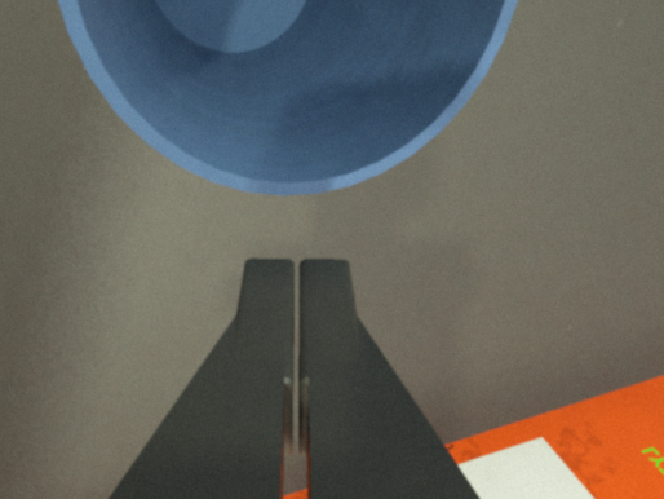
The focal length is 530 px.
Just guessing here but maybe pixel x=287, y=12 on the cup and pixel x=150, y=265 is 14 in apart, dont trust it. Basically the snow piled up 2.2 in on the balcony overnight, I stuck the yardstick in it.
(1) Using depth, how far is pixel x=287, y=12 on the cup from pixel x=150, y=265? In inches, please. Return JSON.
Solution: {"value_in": 4.5}
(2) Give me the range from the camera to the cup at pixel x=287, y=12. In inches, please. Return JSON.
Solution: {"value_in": 7.3}
